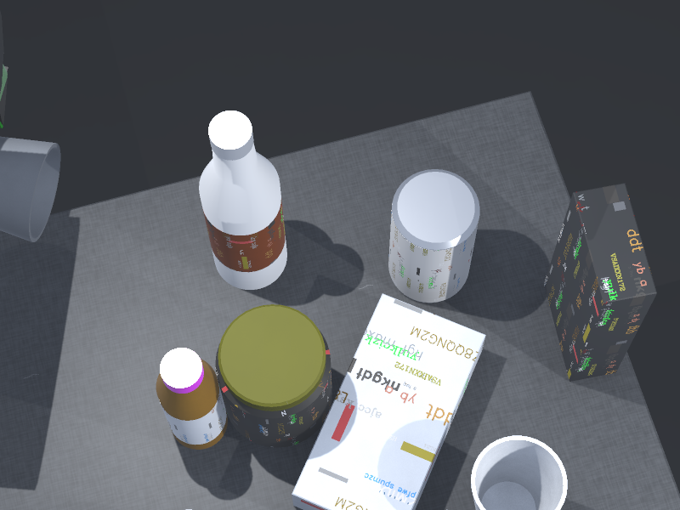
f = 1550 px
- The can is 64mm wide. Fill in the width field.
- 64mm.
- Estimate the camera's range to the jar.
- 1133mm.
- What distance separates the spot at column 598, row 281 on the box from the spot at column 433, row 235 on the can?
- 140mm.
